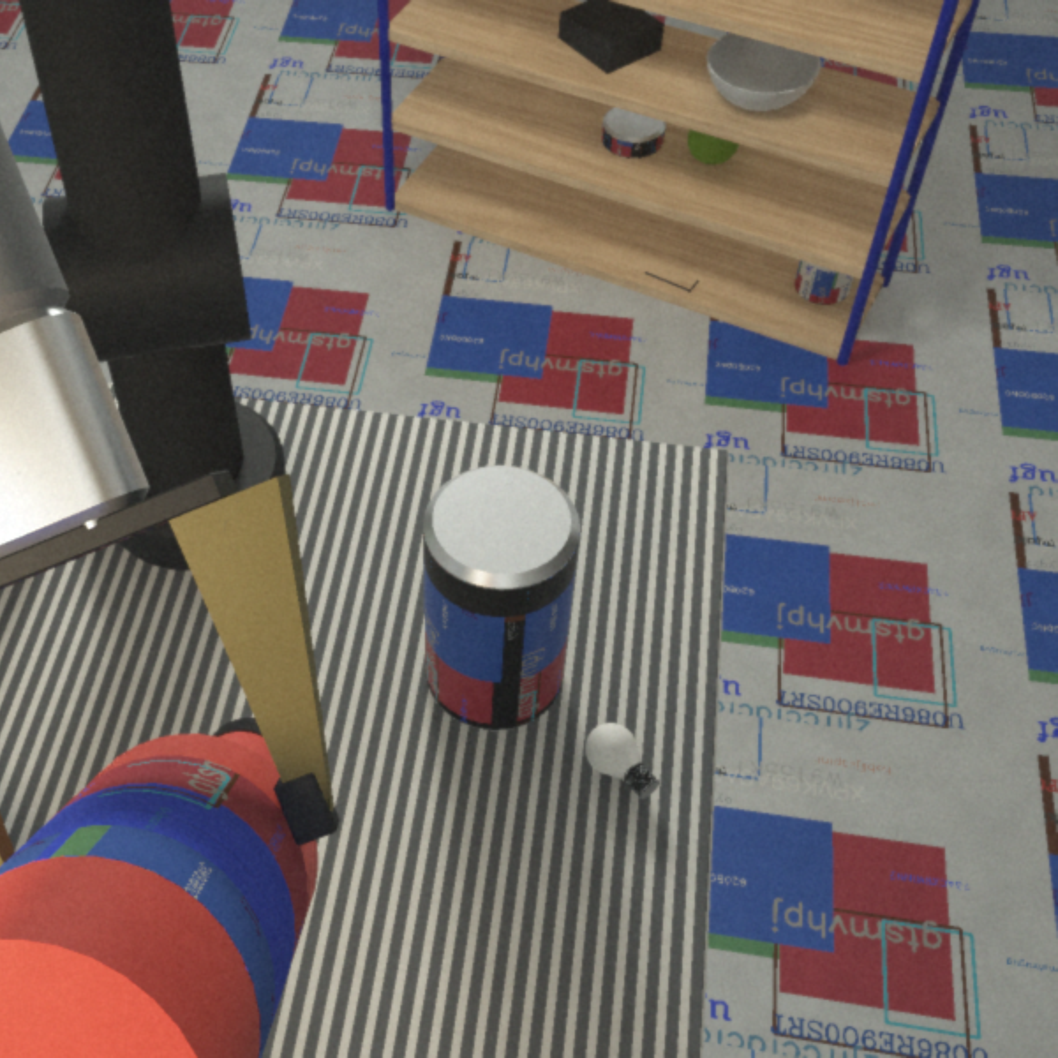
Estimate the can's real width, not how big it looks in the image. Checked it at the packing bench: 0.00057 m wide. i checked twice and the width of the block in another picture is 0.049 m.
About 0.062 m, going by the photo. Is 0.00057 m a typo?
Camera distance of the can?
0.596 m
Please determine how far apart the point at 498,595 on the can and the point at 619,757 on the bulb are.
0.112 m
